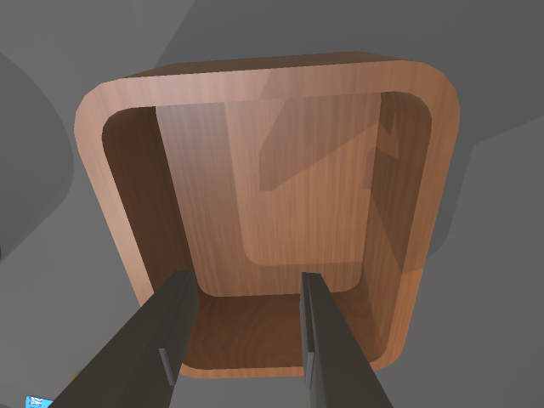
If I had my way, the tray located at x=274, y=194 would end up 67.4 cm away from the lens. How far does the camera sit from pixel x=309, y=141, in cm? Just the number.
13
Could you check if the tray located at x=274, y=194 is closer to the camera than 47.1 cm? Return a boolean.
true
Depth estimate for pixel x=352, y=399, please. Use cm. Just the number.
6.2
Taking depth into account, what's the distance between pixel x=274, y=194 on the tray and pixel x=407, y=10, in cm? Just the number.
8.8
